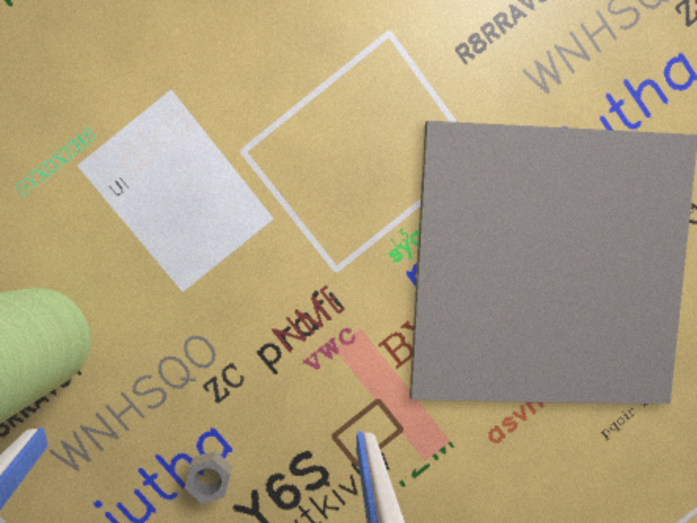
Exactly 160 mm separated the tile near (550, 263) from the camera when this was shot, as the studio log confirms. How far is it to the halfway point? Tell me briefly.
That comes to 80 mm.
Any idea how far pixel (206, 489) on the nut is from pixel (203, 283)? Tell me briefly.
It comes to 67 mm.
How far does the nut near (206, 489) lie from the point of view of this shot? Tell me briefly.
Depth: 141 mm.
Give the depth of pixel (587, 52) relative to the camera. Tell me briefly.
163 mm from the camera.
